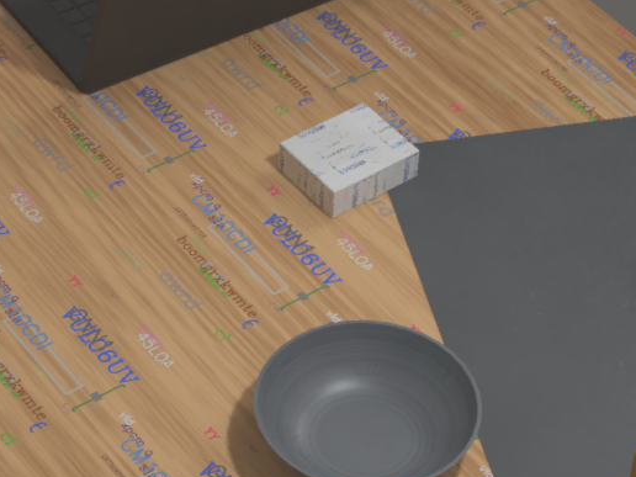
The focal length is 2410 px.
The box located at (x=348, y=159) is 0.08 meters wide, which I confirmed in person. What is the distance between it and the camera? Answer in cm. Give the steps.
Actual size = 8.0 cm (from the question)
Endpoints: (297, 185), (398, 134)
Size in the image = √((398 - 297)² + (185 - 134)²) = 113 px
Distance = focal length · actual size / size in the image = 2410 · 8.0 / 113 = 170.6 cm
